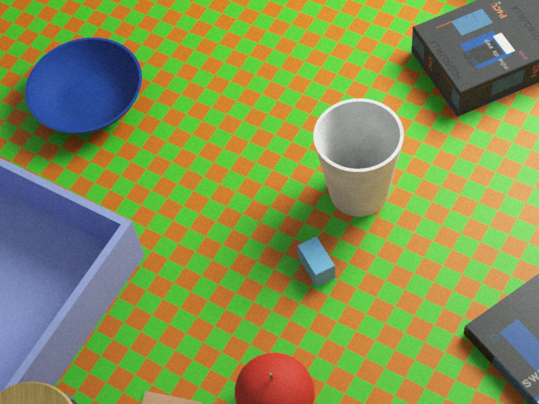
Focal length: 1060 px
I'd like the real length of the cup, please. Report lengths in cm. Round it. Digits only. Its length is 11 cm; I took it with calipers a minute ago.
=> 11
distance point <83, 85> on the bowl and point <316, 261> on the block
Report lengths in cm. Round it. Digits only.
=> 34
